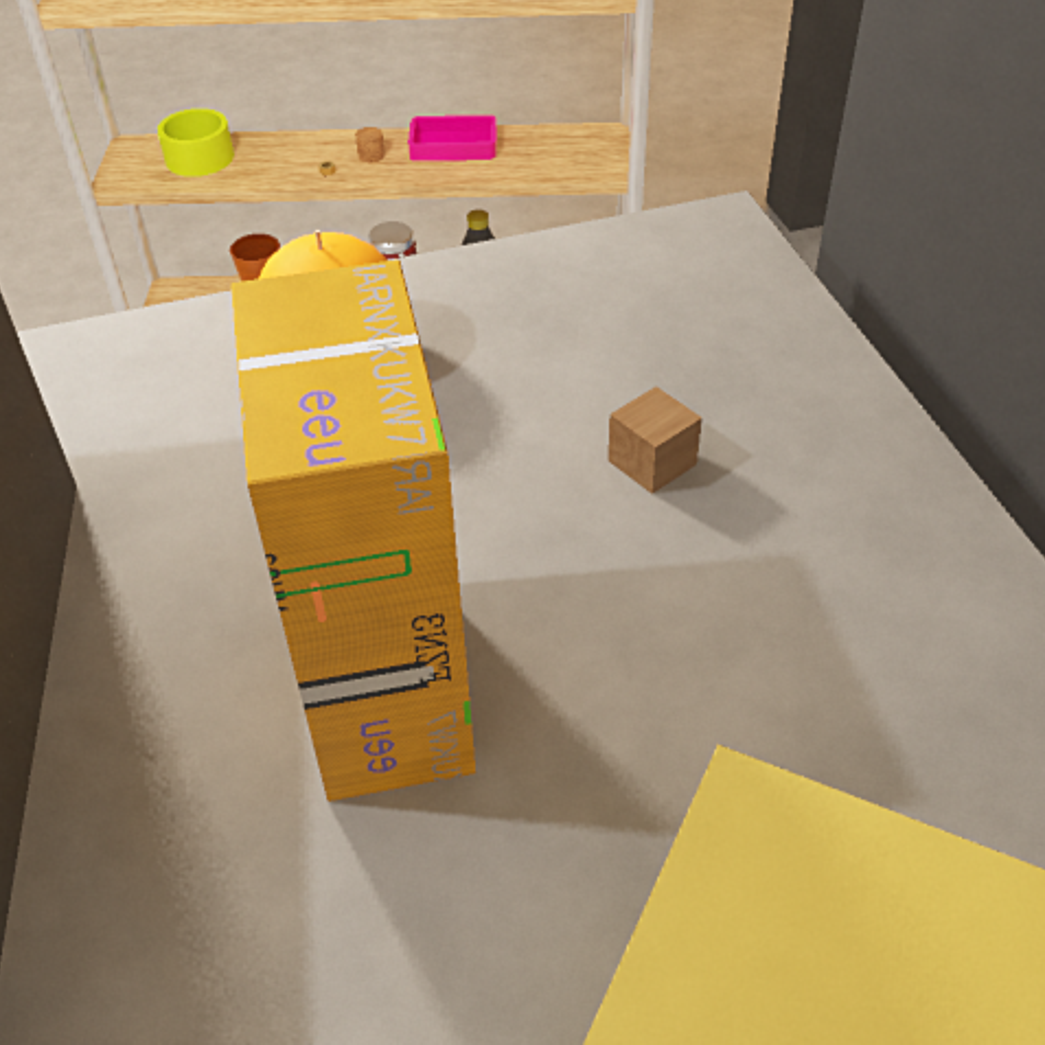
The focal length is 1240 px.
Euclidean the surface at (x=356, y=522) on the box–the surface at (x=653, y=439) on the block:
0.233 m
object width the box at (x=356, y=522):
0.058 m
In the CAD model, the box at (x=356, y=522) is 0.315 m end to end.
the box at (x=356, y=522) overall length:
0.315 m
